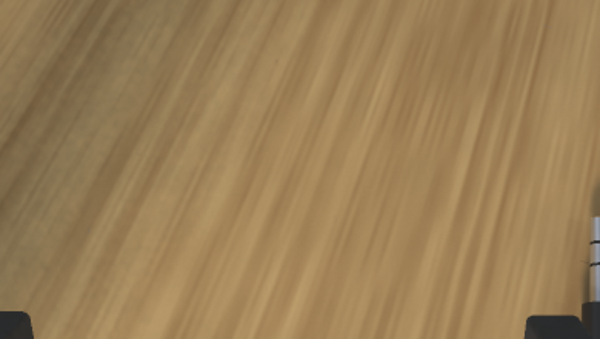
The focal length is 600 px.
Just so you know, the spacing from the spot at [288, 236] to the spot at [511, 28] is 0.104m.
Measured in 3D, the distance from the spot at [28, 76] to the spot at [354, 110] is 0.106m.
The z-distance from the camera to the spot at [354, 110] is 0.191m.
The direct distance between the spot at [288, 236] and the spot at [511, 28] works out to 0.104m.
